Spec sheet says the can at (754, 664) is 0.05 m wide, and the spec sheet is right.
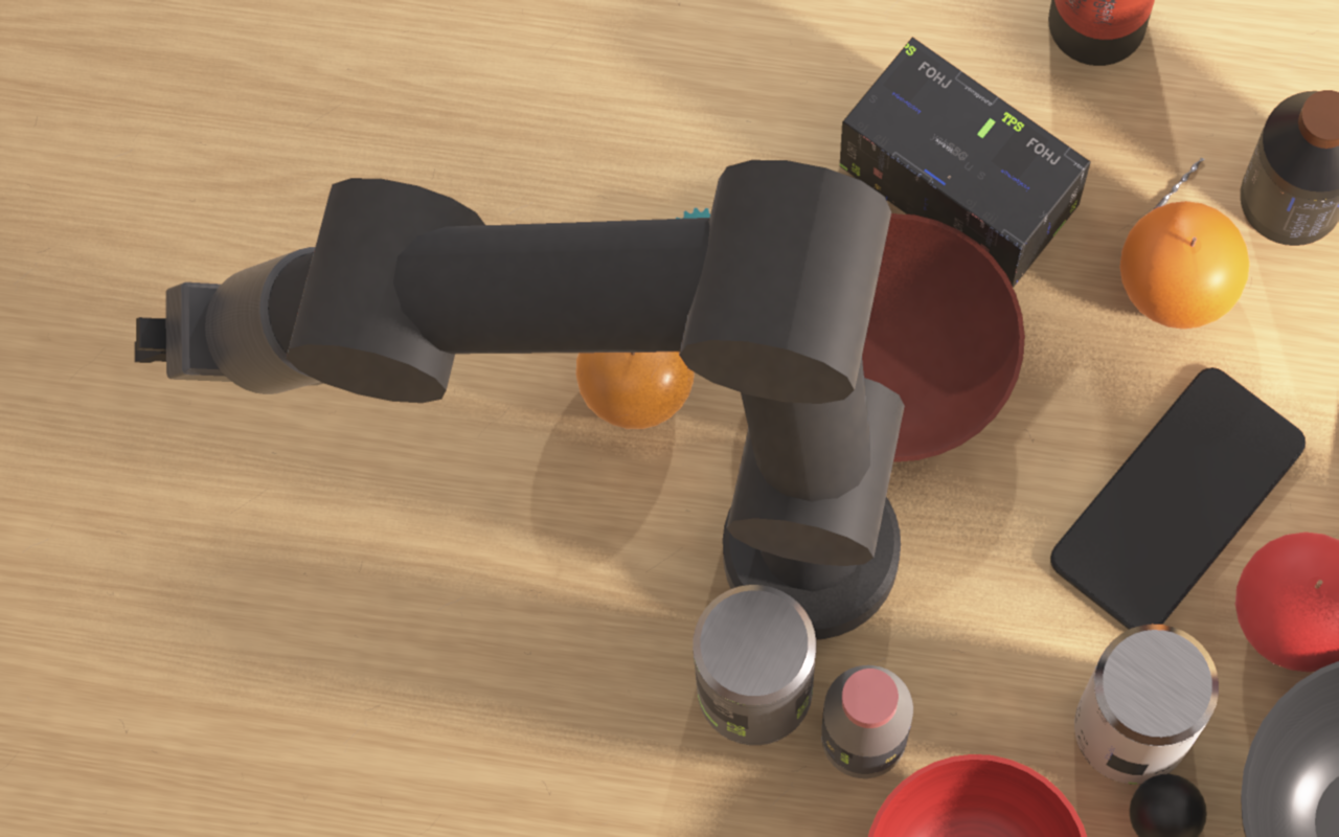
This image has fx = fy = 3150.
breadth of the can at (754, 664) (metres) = 0.05
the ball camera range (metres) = 1.36
